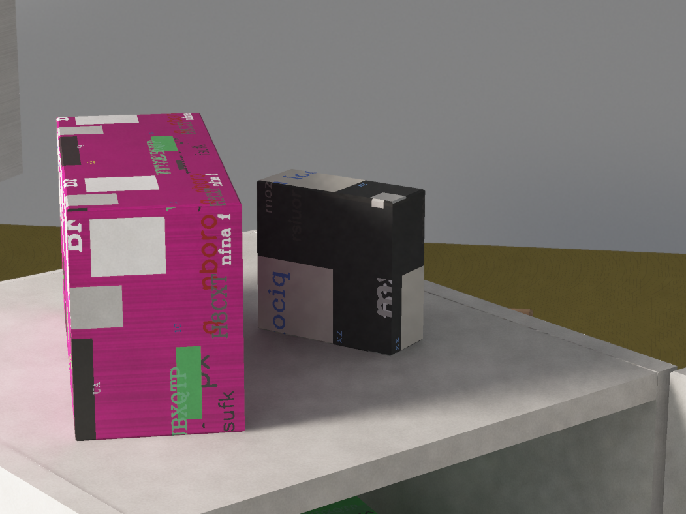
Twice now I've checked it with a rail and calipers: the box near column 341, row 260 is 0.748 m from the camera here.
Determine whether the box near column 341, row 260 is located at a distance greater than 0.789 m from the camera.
No

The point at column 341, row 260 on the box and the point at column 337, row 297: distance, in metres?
I get 0.015 m.

